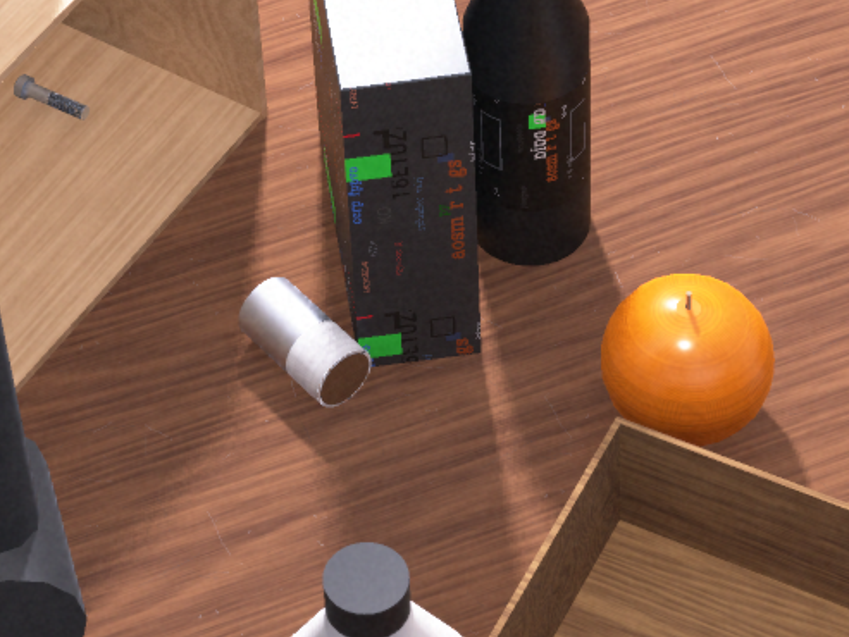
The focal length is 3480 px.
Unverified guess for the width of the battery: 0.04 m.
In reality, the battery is 0.03 m wide.
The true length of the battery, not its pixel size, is 0.07 m.
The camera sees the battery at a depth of 1.64 m.
